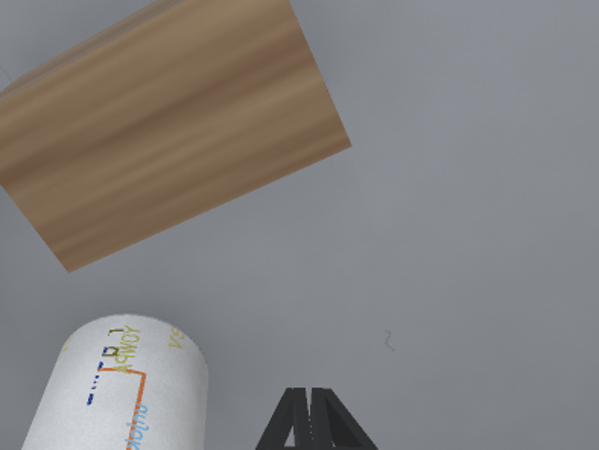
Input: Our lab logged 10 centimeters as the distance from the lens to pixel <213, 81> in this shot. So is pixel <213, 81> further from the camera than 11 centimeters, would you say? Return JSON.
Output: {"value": false}
